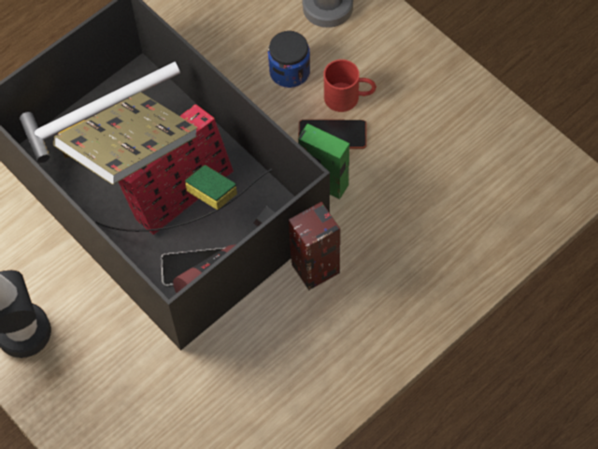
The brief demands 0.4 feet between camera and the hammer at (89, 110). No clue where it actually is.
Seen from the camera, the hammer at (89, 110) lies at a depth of 8.9 feet.
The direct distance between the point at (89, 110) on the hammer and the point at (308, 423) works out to 2.5 feet.
